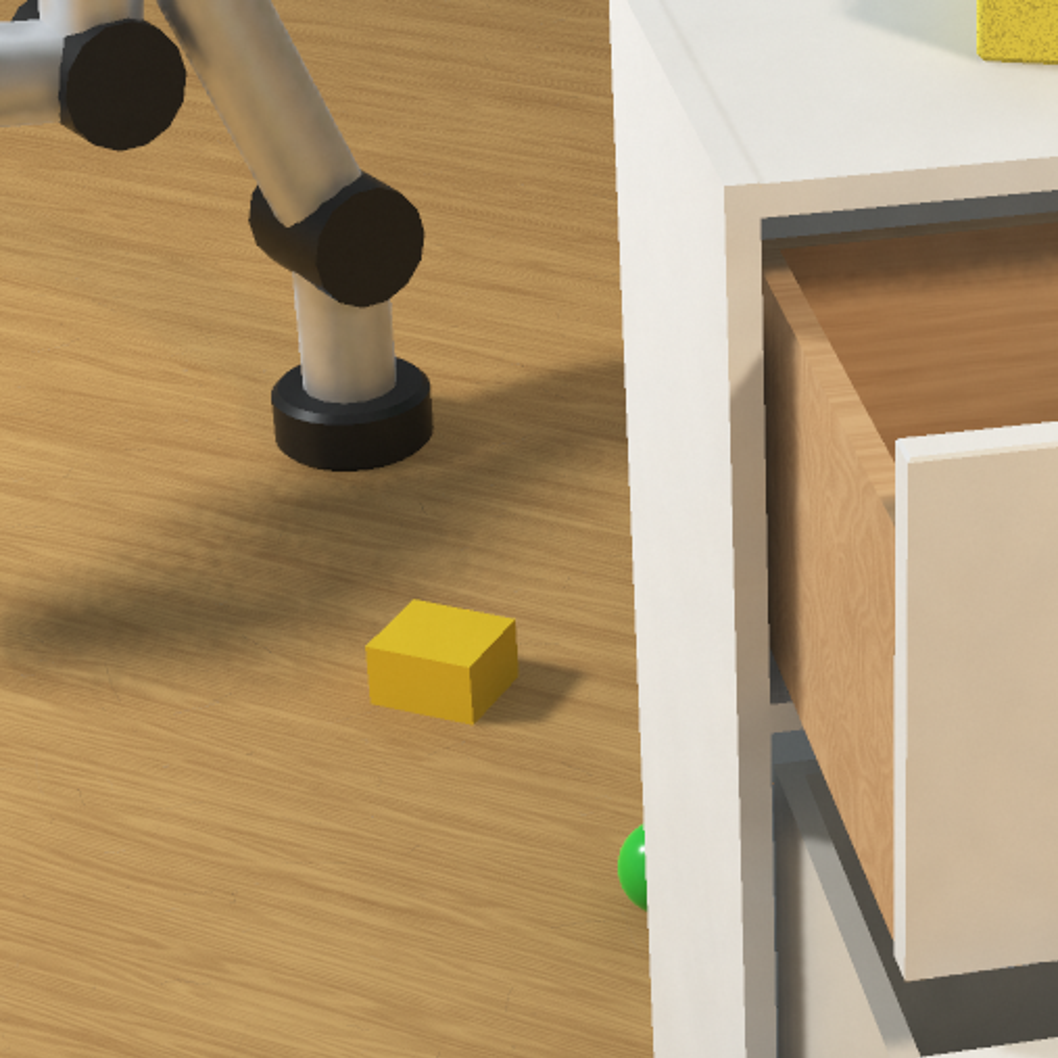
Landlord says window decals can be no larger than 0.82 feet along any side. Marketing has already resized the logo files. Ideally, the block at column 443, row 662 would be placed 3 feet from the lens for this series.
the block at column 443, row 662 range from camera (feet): 5
